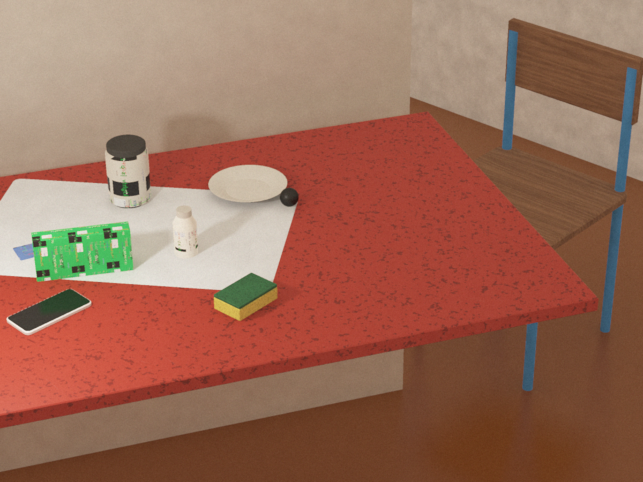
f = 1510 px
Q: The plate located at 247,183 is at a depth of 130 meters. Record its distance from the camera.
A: That 130 meters doesn't fit this picture. I'd estimate 3.22 meters.
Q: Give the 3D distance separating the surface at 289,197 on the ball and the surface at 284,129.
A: 0.51 meters
